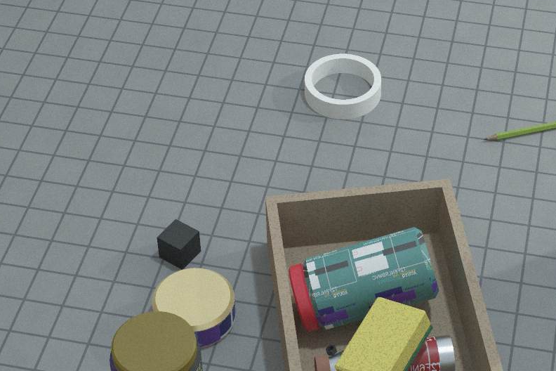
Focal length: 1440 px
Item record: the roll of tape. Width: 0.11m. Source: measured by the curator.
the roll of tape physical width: 0.11m
